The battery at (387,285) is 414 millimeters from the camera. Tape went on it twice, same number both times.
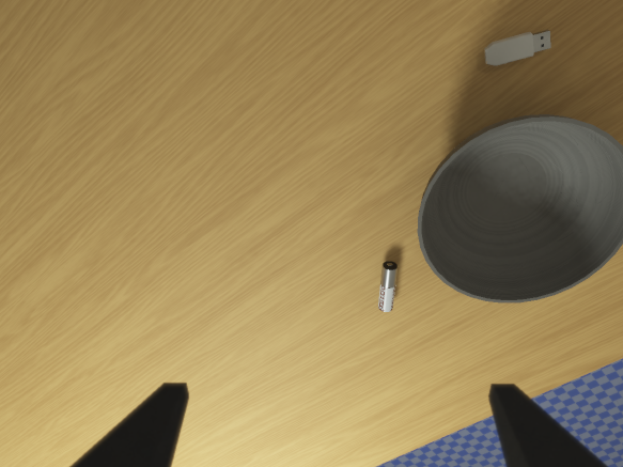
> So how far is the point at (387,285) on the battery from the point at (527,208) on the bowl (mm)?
125
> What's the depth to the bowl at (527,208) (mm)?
377
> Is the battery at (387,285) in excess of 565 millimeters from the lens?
Nope
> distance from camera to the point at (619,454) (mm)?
1427
